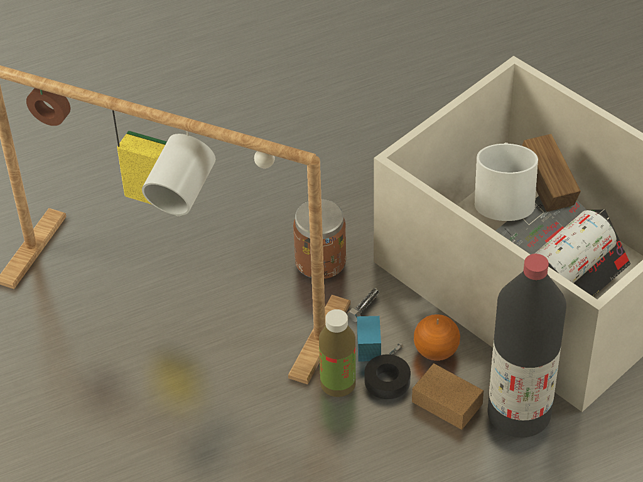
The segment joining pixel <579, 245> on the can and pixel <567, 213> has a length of 0.14 m.
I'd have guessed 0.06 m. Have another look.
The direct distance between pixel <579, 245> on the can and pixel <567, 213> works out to 0.14 m.
